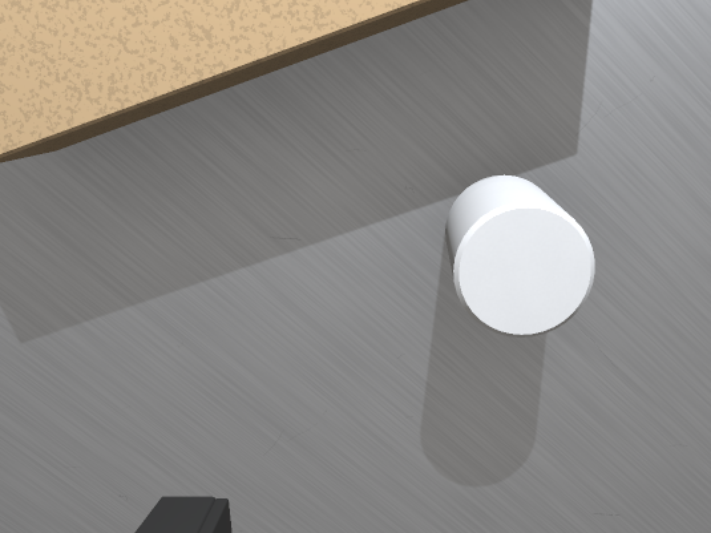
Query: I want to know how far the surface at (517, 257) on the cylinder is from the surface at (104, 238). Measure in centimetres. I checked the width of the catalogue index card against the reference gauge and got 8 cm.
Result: 14 cm
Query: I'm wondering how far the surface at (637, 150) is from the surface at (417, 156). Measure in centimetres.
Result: 7 cm
